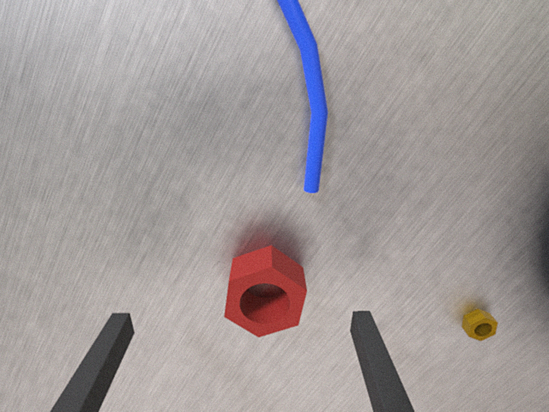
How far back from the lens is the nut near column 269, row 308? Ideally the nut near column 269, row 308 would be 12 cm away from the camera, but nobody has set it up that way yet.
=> The depth of the nut near column 269, row 308 is 15.2 cm.
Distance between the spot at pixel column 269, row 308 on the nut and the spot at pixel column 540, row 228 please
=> As the crow flies, the spot at pixel column 269, row 308 on the nut to the spot at pixel column 540, row 228 is 12.4 cm.
